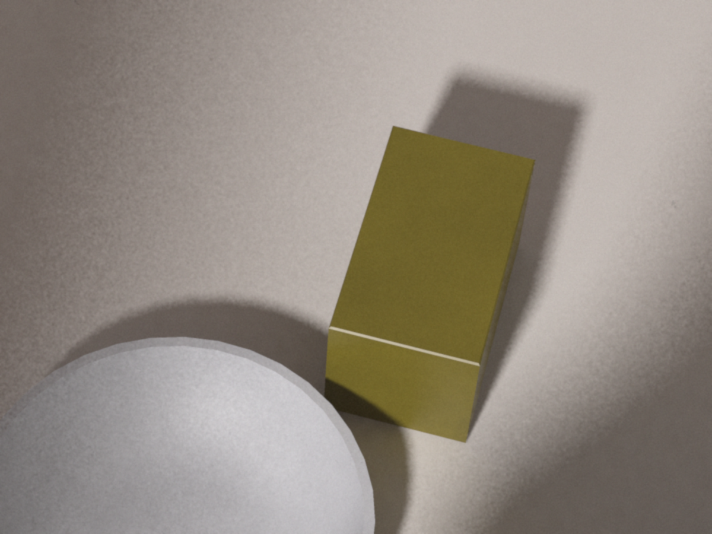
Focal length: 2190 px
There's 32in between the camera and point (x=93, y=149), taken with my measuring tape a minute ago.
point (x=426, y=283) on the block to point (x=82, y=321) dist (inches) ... 5
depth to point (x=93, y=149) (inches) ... 32
